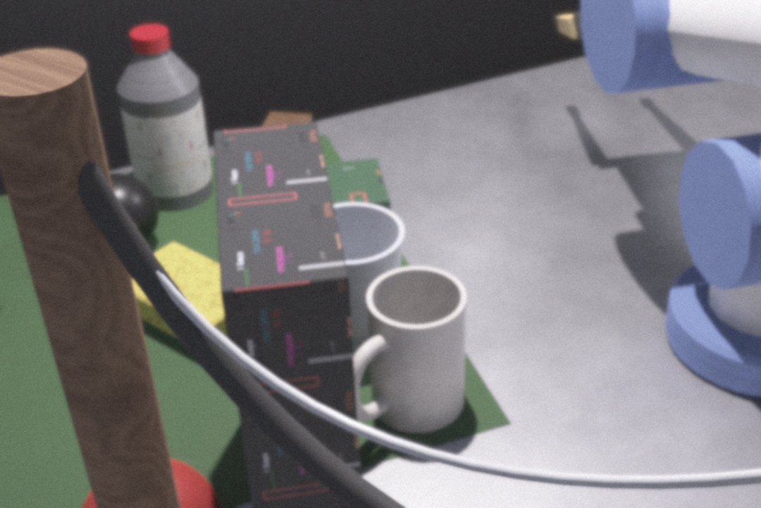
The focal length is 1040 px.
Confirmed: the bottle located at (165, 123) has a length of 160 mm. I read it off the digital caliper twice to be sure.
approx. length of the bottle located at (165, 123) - 160 mm.
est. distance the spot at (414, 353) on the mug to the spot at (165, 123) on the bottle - 341 mm.
